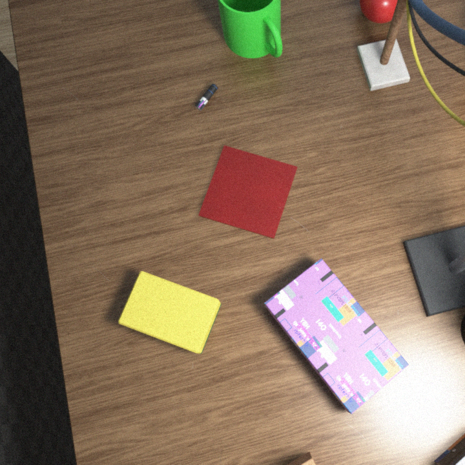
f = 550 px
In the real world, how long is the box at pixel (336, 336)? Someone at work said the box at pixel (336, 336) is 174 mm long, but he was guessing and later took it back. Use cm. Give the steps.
Distance ≈ 68.7 cm
Endpoints: (291, 281), (379, 389)
Size in pixels = √((379 - 291)² + (389 - 281)²) = 139 px
Actual size = distance · size in pixels / focal length = 68.7 · 139 / 550 = 17.4 cm
